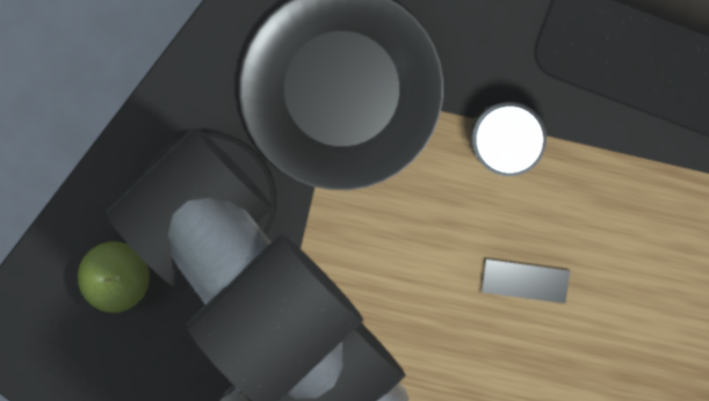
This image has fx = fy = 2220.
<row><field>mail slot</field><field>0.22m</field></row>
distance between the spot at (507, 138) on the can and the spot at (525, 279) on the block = 0.16m
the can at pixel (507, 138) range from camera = 1.97m
